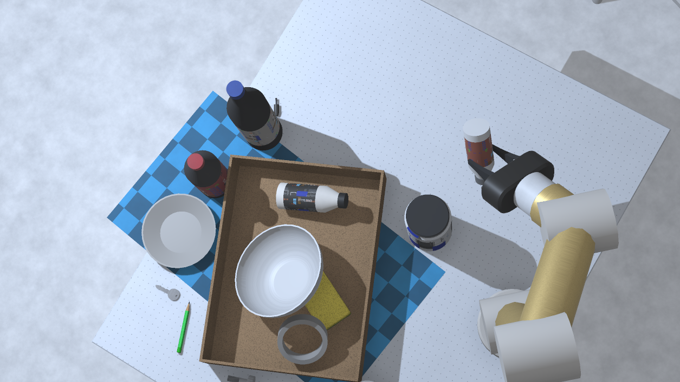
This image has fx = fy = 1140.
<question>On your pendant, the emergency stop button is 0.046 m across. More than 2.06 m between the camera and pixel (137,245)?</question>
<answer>yes</answer>
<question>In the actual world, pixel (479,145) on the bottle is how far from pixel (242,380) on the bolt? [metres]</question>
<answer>0.64</answer>
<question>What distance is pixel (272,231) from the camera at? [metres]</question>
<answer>2.2</answer>
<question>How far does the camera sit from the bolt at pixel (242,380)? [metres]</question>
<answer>2.17</answer>
